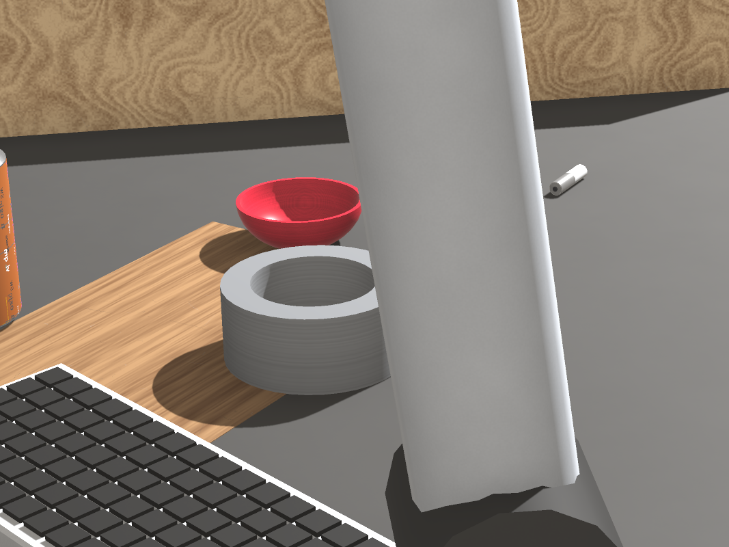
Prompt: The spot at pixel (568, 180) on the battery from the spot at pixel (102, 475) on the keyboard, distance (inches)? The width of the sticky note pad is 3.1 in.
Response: 20.7 in

